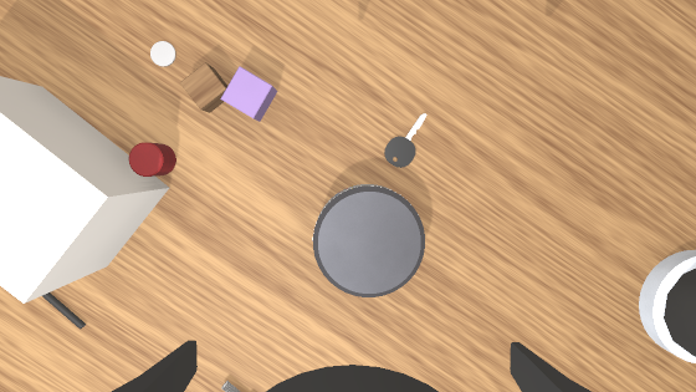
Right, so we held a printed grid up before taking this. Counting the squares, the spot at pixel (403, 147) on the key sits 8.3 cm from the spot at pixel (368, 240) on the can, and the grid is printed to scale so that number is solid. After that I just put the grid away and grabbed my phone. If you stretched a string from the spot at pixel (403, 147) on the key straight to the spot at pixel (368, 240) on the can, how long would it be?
8.3 cm

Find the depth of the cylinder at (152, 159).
33.3 cm

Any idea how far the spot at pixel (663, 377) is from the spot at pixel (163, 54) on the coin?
49.4 cm

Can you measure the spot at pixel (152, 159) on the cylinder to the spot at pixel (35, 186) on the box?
8.2 cm

